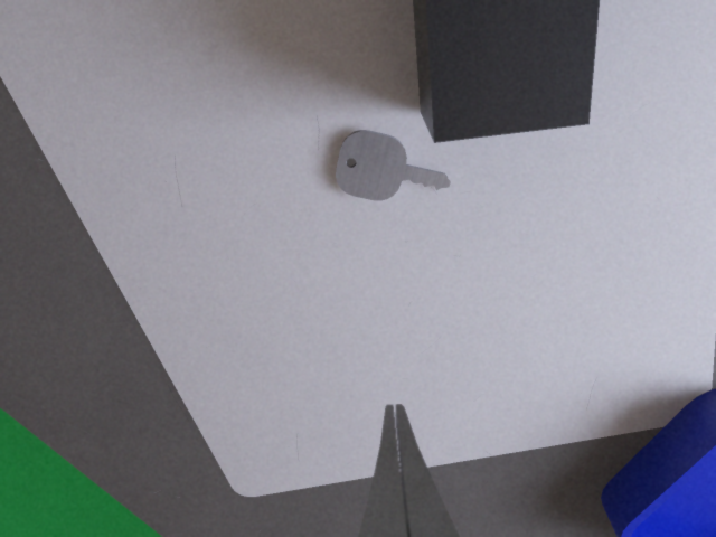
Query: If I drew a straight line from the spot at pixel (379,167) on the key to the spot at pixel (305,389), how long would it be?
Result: Estimated: 12.7 cm.
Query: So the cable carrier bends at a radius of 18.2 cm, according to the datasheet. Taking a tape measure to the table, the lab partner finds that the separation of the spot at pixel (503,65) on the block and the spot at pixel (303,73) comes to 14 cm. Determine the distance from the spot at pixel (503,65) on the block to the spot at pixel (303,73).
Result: It's 14 cm.
